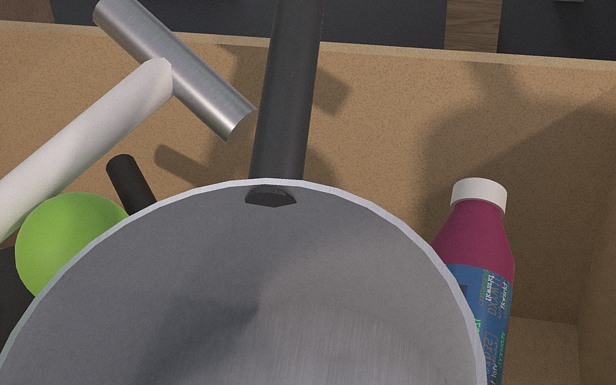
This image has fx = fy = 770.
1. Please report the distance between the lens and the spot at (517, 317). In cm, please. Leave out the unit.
60
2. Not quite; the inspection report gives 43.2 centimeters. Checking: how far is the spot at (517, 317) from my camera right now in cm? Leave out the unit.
43.2
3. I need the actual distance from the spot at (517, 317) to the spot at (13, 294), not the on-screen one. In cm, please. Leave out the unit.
27
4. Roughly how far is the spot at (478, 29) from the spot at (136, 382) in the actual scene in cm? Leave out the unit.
137.8
